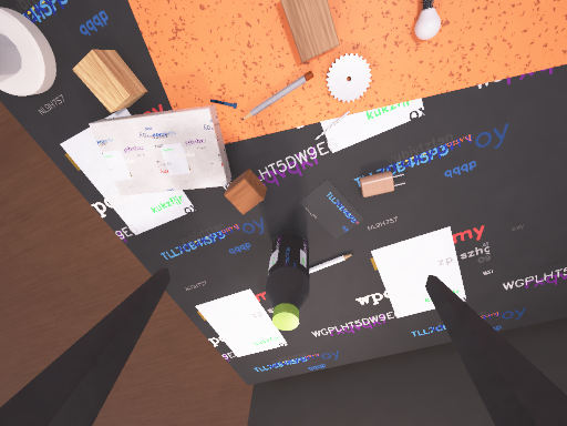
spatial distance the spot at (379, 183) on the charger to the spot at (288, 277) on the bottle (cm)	17
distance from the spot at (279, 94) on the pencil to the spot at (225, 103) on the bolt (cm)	6.8
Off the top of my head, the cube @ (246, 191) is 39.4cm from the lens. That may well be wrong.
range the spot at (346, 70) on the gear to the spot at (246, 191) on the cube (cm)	18.3
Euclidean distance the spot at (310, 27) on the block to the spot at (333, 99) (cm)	8.2
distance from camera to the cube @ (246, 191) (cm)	36.7
